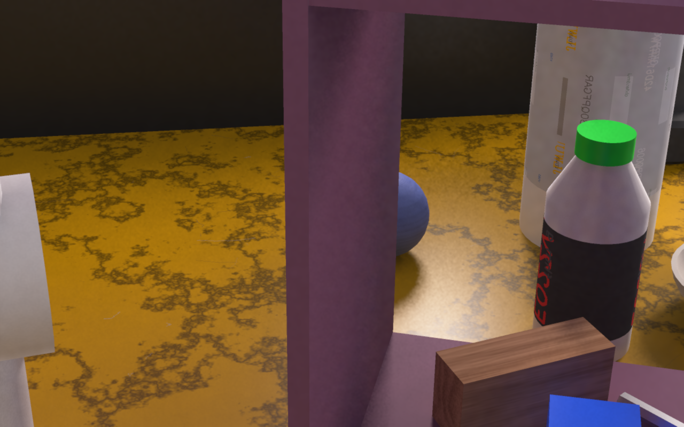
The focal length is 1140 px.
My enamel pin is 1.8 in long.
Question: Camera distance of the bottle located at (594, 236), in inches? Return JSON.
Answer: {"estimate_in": 22.9}

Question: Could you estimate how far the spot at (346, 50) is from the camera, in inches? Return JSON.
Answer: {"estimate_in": 16.6}

